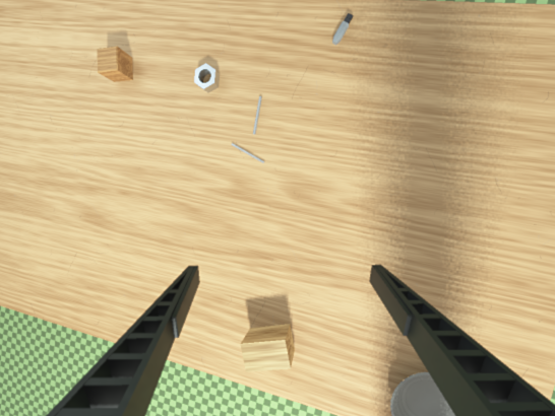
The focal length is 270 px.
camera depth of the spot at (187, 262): 440 mm
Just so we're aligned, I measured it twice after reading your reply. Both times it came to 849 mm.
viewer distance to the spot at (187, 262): 849 mm
